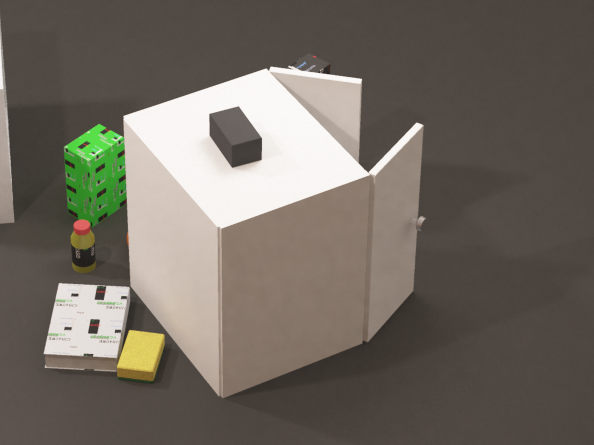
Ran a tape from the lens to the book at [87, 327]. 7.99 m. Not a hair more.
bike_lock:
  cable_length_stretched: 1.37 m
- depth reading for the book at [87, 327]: 7.99 m.
